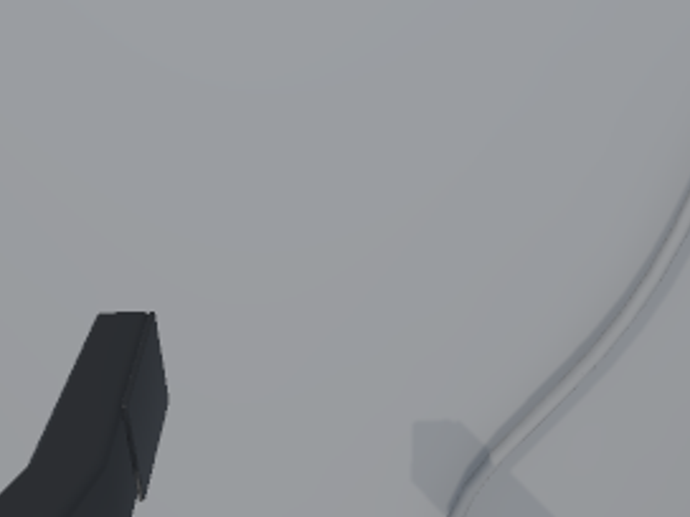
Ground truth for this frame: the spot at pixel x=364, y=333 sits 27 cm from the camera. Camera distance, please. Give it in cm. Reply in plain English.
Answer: No need to estimate: it's 27 cm.
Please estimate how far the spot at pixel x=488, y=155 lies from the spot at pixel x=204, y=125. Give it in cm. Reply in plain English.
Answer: It comes to 5.9 cm.
